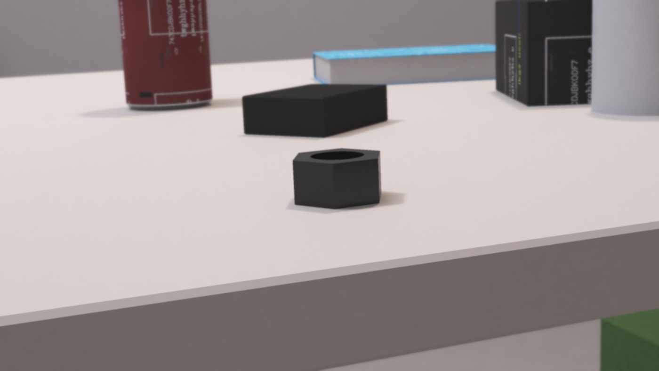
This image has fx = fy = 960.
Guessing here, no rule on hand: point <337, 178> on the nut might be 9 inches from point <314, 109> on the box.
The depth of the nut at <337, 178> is 14 inches.
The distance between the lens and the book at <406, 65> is 33 inches.
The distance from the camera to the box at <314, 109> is 21 inches.
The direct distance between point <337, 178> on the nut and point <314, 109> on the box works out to 7 inches.
